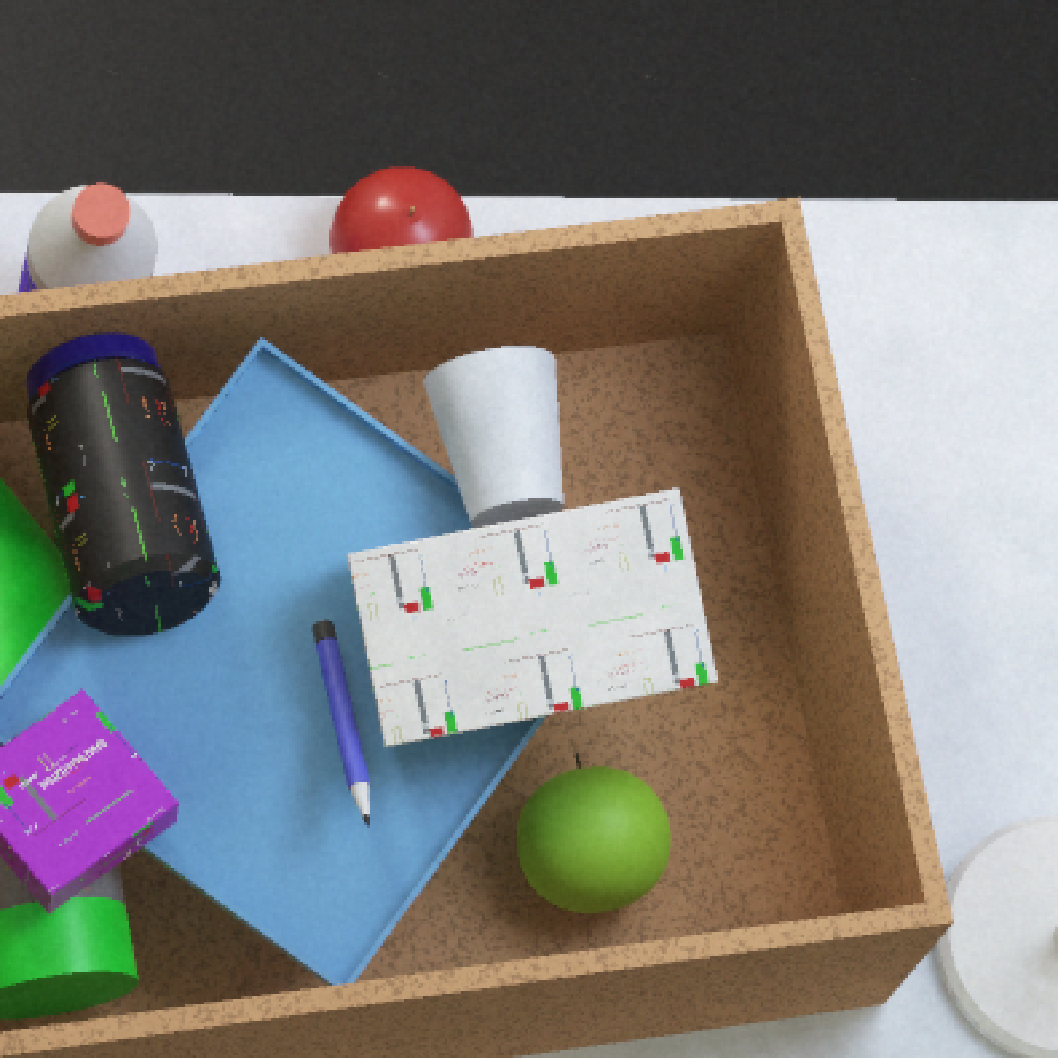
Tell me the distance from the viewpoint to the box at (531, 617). 3.05 m
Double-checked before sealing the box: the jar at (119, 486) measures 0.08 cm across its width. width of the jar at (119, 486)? About 0.08 m, going by the photo. Is 0.08 cm a typo?
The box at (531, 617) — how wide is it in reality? 0.1 m
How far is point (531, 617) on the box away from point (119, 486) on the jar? 0.22 m
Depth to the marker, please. 3.09 m
